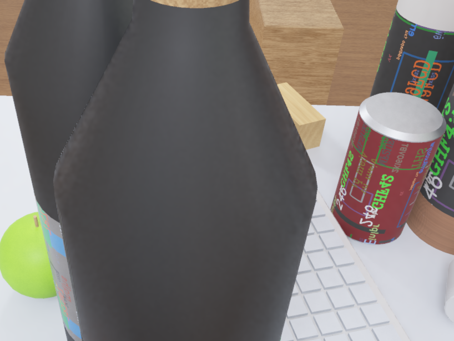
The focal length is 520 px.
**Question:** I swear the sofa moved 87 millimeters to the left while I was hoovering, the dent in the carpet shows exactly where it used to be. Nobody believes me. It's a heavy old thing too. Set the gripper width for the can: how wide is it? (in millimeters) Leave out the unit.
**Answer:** 63

